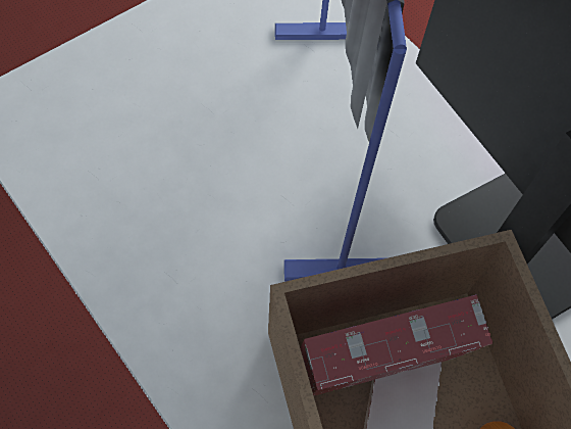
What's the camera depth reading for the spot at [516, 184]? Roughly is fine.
0.95 m.
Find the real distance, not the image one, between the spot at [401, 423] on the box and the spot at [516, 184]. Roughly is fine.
0.35 m.
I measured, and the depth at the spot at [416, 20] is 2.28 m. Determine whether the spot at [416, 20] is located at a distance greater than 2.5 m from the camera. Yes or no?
No.
